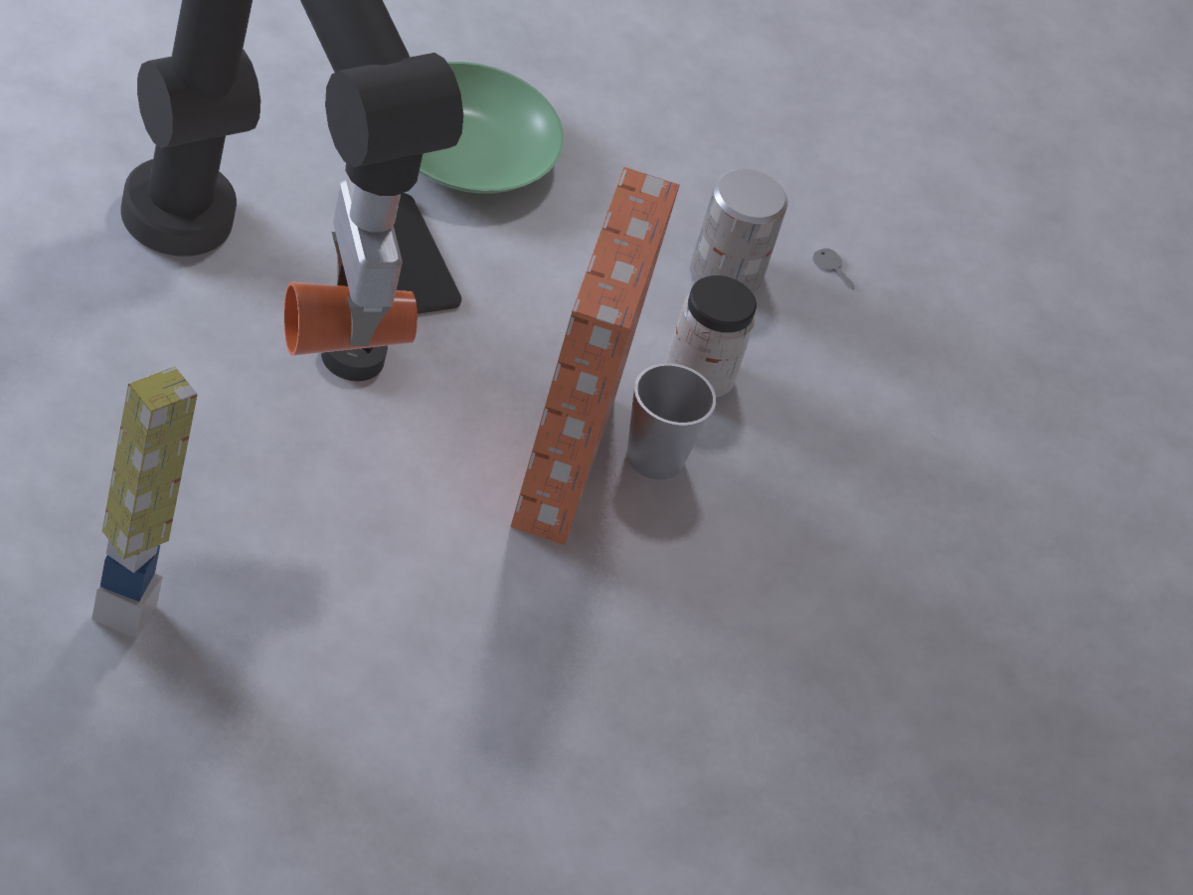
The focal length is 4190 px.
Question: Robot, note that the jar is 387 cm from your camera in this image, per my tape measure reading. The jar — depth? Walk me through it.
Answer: Distance = 387.0 cm, as given
Answer: 387.0 cm
